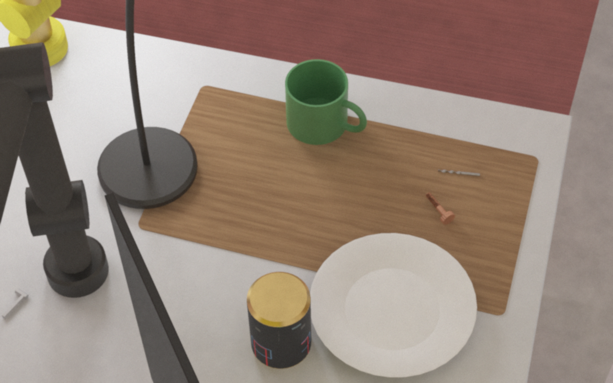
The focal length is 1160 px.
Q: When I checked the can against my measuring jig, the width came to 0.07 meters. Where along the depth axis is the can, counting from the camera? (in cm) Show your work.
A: Real size ≈ 7.0 cm (given)
Endpoints: (248, 321), (310, 319)
Apparent size = √((310 − 248)² + (321 − 319)²) = 62 px
Depth = focal length × real size / apparent size = 1160 × 7.0 / 62 = 131.0 cm
